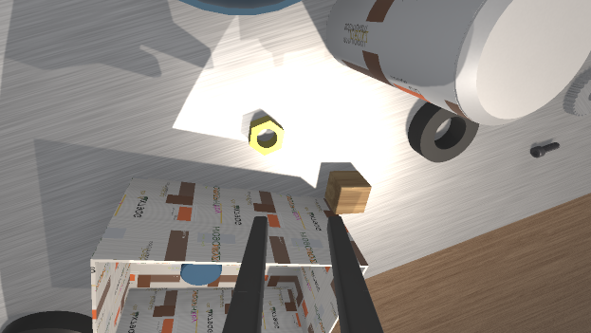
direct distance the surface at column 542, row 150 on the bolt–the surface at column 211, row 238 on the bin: 36 centimeters
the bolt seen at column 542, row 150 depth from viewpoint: 30 centimeters
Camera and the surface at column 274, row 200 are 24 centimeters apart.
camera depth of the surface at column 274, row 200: 24 centimeters
